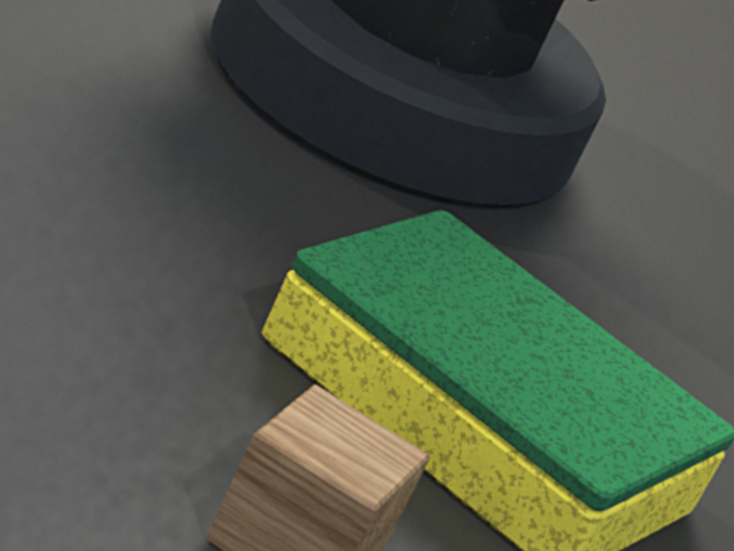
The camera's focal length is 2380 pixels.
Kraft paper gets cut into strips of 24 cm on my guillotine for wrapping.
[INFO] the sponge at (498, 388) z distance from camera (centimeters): 62
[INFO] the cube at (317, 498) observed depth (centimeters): 55
